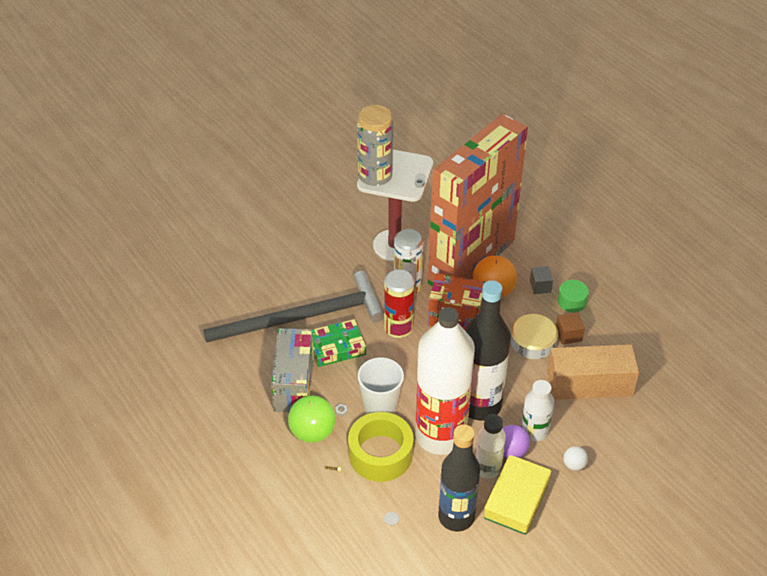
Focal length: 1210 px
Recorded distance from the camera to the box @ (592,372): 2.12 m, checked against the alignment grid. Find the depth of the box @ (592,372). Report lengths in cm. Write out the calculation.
Depth ≈ 212.0 cm (given)
So the depth is 212.0 cm.
